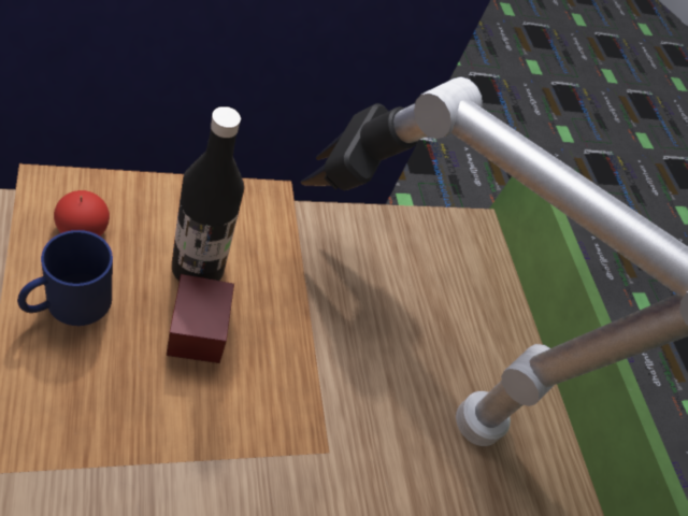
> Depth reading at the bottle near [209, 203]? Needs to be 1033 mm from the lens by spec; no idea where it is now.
825 mm
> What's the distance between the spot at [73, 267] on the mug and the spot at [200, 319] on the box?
195 mm
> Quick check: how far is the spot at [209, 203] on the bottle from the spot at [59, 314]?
248 mm
